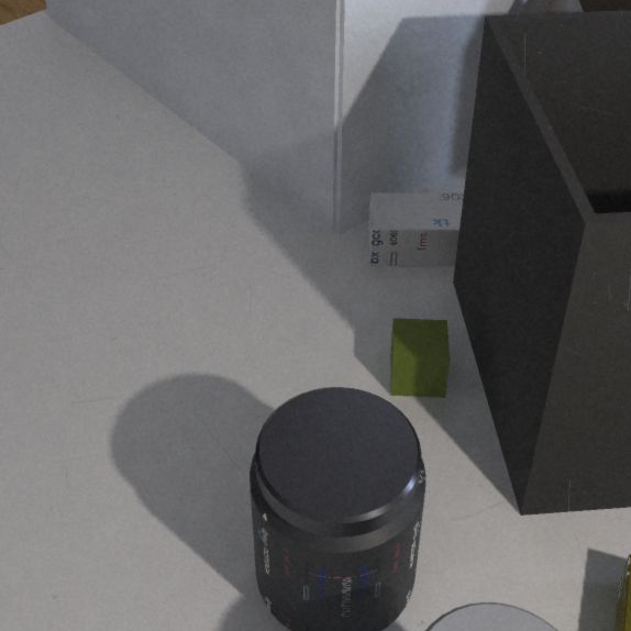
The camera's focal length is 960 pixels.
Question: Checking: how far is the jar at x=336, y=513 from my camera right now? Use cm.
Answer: 43.9 cm

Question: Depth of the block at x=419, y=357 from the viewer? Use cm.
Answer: 61.3 cm

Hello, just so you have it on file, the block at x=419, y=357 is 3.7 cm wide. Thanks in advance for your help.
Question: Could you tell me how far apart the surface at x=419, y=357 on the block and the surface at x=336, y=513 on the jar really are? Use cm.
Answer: 18.8 cm

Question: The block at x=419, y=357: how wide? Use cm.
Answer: 3.7 cm

